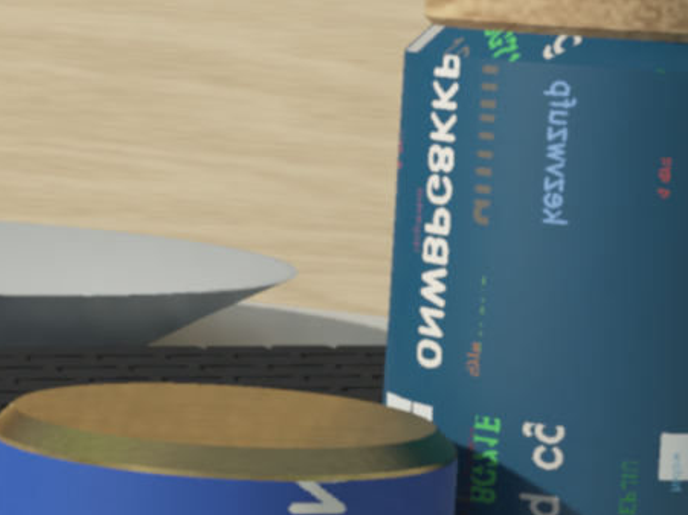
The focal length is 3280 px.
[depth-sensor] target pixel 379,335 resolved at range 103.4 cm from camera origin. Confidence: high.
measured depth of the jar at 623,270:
61 cm.
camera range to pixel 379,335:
103.4 cm.
